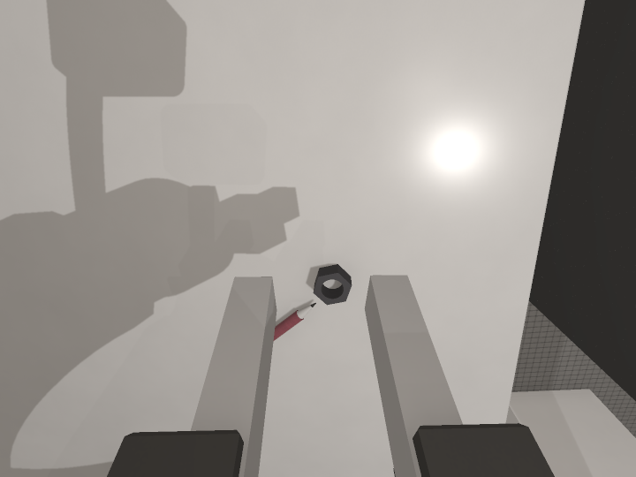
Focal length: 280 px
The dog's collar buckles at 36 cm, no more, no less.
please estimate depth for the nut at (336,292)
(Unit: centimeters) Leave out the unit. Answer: 22
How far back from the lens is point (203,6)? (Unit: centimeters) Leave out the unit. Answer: 16
